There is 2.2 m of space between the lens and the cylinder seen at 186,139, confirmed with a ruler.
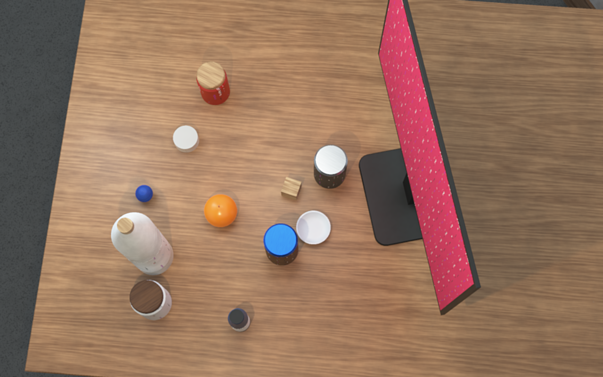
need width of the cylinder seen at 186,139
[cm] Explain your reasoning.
Depth ≈ 220.0 cm (given)
Edges: (175, 144), (197, 133)
Apparent size = √((197 − 175)² + (144 − 133)²) = 25 px
Focal length ≈ 820 px
True size = depth × apparent size ÷ focal length = 220.0 × 25 ÷ 820 = 6.7 cm
